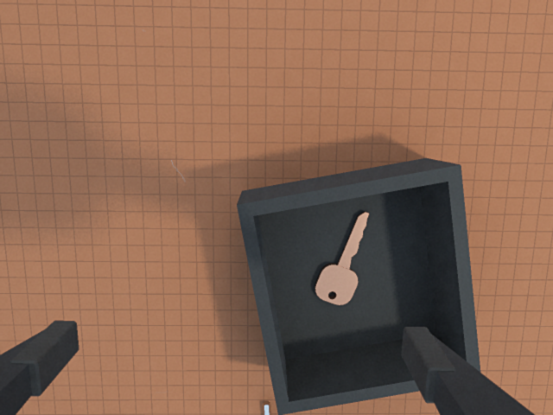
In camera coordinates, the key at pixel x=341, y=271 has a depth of 20 centimeters.
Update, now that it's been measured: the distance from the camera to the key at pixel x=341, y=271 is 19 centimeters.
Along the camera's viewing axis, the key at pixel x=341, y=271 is 19 centimeters out.
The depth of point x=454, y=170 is 15 centimeters.
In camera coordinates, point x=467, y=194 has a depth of 19 centimeters.
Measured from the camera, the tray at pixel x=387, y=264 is 19 centimeters away.
